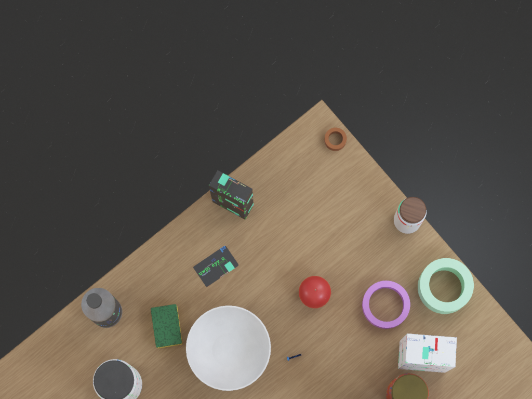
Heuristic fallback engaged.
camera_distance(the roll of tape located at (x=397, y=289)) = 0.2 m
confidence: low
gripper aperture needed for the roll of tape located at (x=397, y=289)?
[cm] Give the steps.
Depth ≈ 293.1 cm
Edge pixels: (369, 321), (403, 287)
Span in the image = √((403 - 369)² + (321 - 287)²) = 48 px
Focal length ≈ 1360 px
Real span = depth × span in the image / focal length = 293.1 × 48 / 1360 = 10.3 cm
